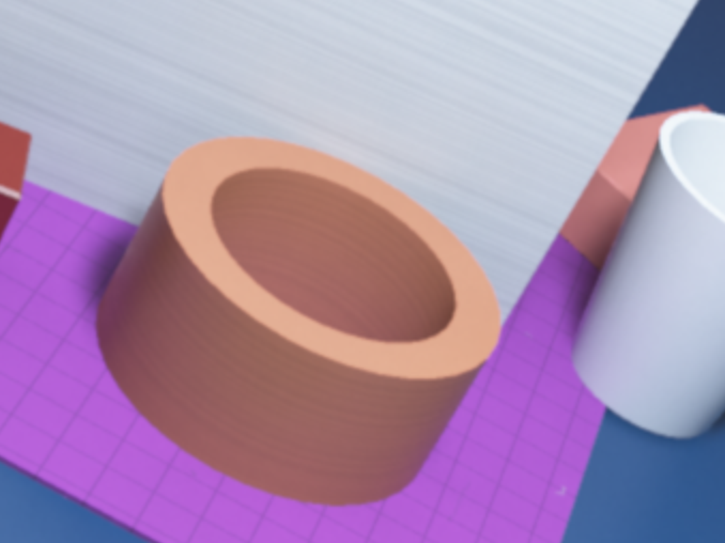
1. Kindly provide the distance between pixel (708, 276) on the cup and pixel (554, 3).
~10.3 cm.
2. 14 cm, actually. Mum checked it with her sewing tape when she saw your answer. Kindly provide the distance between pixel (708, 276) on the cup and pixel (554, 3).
14 cm.
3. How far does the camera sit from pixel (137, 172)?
~119.5 cm.
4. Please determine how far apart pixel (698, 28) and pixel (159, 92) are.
~53 cm.
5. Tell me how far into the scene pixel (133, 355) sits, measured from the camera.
~110.6 cm.
